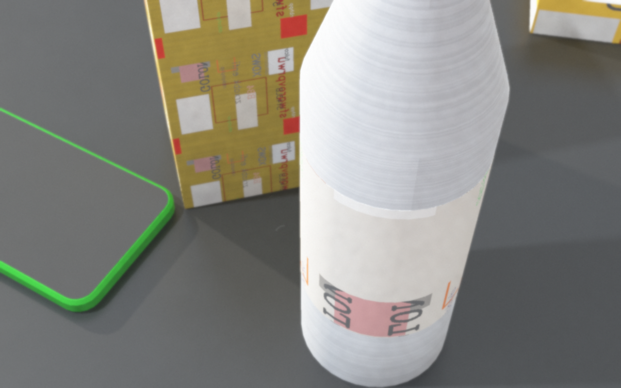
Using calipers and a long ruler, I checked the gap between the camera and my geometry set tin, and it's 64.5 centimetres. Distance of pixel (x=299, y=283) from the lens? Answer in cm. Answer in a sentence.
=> Relative to the camera, pixel (x=299, y=283) sits at a depth of 36.5 centimetres.
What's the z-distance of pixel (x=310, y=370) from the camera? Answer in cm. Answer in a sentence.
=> In camera coordinates, pixel (x=310, y=370) has a depth of 34 centimetres.
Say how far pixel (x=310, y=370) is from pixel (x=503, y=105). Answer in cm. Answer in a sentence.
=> A straight line from pixel (x=310, y=370) to pixel (x=503, y=105) would be 15 centimetres long.
